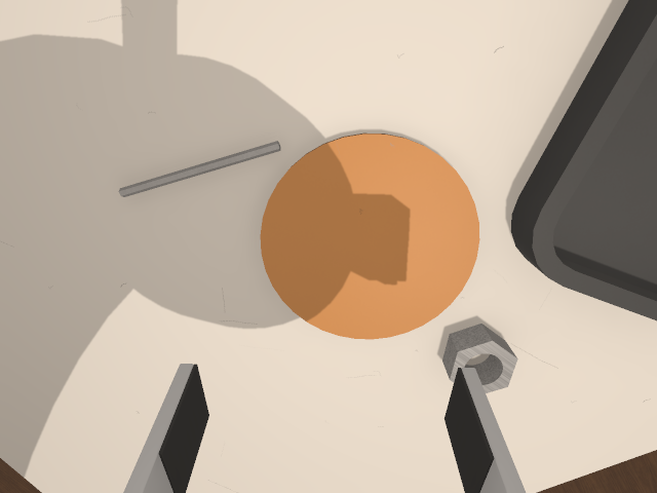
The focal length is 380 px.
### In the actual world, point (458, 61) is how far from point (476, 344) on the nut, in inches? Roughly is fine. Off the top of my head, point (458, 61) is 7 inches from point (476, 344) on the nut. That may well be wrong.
4 inches.

